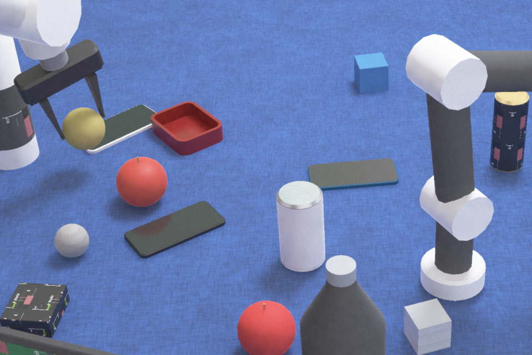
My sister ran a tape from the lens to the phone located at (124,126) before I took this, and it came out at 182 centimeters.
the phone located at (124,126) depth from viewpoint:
182 centimeters
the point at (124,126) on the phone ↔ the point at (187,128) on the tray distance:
11 centimeters
